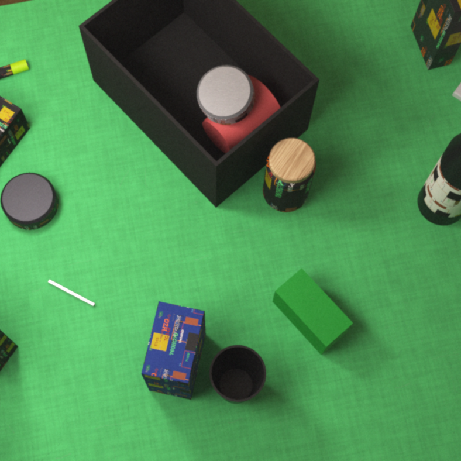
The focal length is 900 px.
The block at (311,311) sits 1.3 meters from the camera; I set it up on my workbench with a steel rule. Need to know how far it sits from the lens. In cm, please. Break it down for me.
Depth ≈ 130.0 cm (your figure)
No estimate is needed, so the answer is 130.0 cm.
